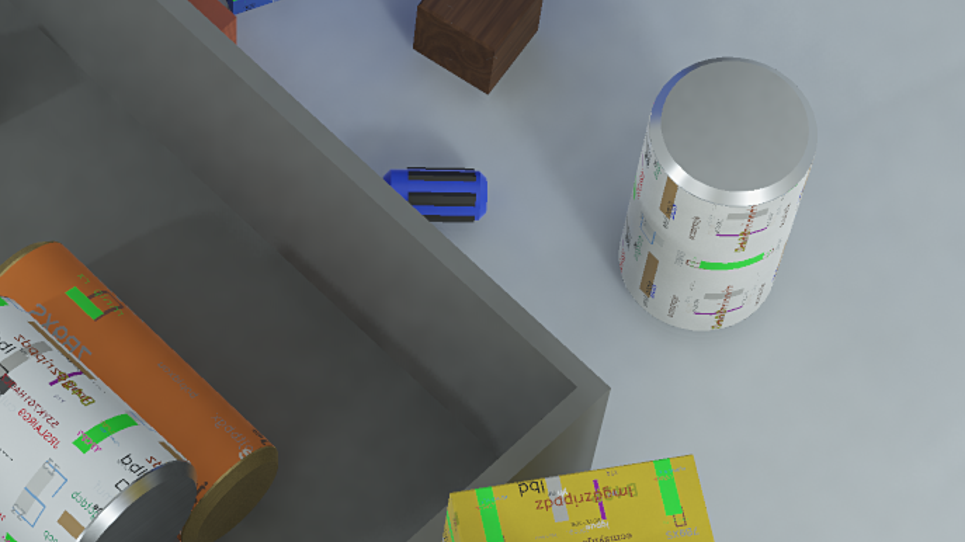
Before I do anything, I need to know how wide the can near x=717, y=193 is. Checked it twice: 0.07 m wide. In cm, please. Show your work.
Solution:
Actual size ~ 7.0 cm (given)
Answer: 7.0 cm
